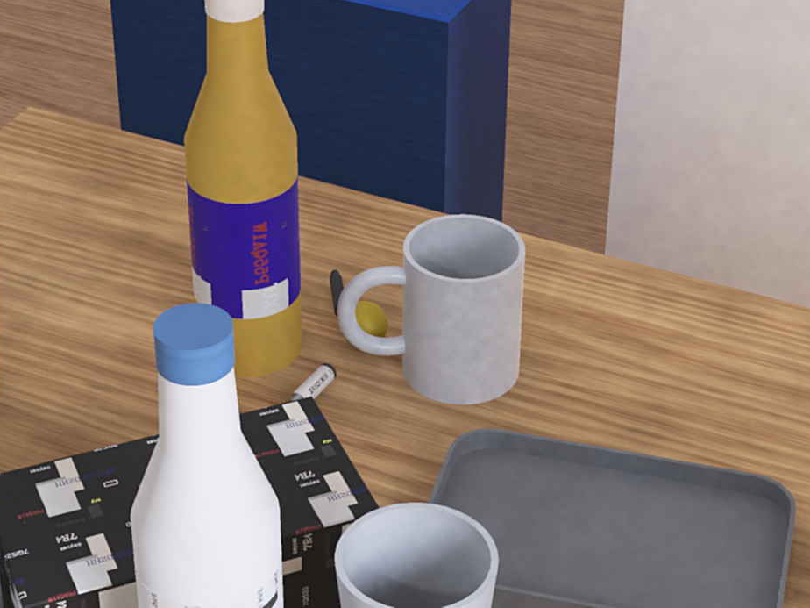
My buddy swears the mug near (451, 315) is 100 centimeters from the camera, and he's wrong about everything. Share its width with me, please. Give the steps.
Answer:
Depth ≈ 104.1 cm
Endpoints: (338, 303), (520, 312)
Span in the image = √((520 - 338)² + (312 - 303)²) = 182 px
Focal length ≈ 1920 px
Real span = depth × span in the image / focal length = 104.1 × 182 / 1920 = 9.9 cm
